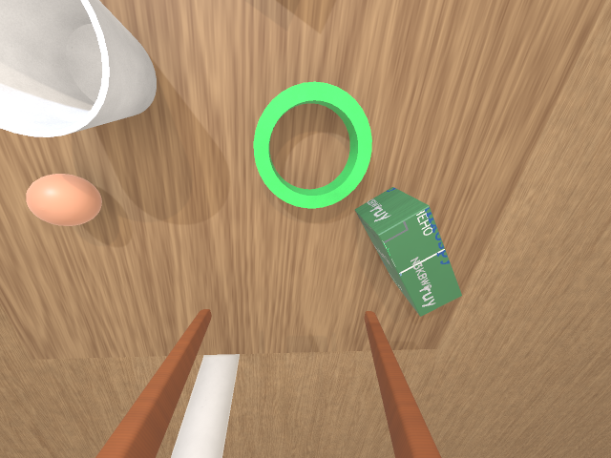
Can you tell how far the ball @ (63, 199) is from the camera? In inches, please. about 6.7 inches
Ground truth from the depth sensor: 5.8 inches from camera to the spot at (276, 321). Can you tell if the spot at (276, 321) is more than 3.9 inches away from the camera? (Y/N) Y
